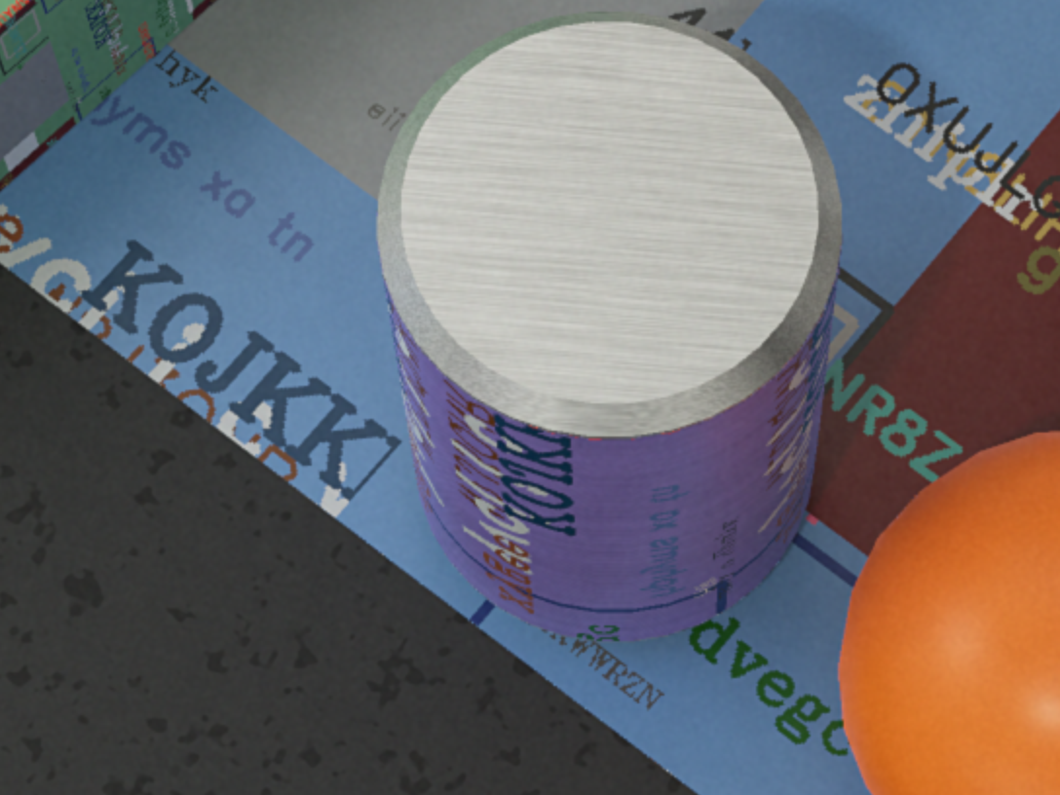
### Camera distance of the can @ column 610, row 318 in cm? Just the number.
57.2

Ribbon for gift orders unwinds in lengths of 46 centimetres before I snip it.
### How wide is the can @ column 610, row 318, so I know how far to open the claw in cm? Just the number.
6.9

